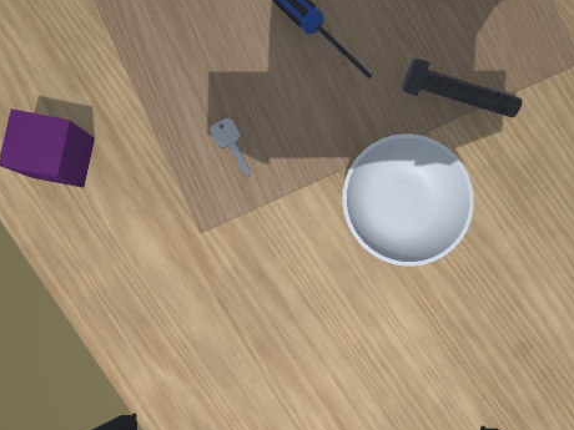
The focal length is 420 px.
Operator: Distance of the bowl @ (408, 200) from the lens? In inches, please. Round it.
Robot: About 13in from the camera.
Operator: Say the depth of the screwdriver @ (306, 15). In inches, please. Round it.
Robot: I'd say 13in.
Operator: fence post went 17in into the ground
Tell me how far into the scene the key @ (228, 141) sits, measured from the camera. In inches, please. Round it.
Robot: Around 13in.
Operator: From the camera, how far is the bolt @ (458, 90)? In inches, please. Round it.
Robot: It's roughly 13in from the lens.
